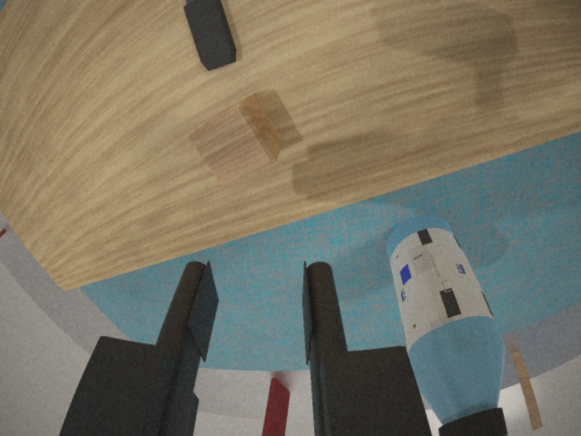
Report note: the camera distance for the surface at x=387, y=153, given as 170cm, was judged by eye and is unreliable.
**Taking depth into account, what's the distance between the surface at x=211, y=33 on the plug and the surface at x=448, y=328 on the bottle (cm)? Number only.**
17.3

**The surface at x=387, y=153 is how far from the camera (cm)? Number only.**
14.3

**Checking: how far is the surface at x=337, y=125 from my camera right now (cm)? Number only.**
13.8

